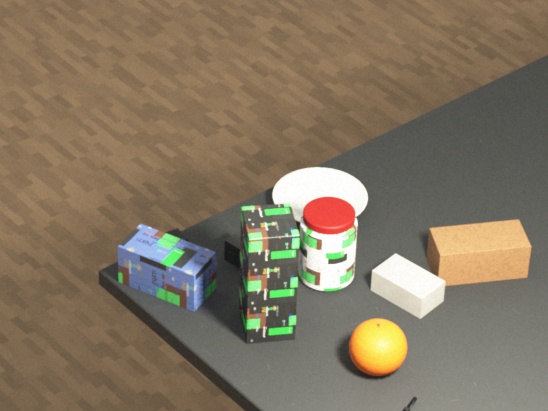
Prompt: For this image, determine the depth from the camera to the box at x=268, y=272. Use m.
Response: Roughly 2.84 m

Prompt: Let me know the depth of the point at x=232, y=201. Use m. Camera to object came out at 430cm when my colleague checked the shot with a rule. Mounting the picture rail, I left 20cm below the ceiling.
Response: 4.3 m

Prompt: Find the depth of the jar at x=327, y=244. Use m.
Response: Roughly 2.93 m

